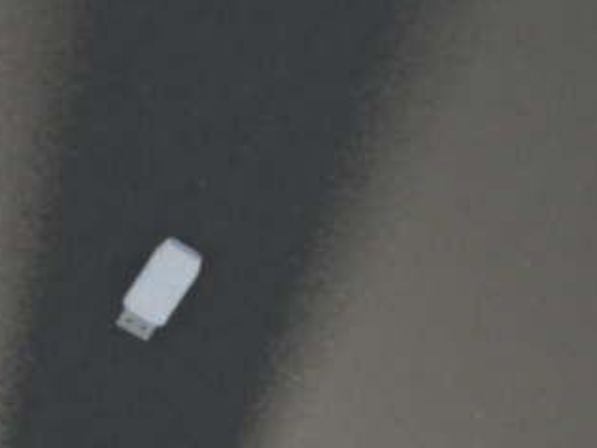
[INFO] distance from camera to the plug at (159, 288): 330 millimeters
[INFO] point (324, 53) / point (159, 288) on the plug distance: 106 millimeters
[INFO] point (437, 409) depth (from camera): 373 millimeters
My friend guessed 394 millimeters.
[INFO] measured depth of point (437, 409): 373 millimeters
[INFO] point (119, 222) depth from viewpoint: 331 millimeters
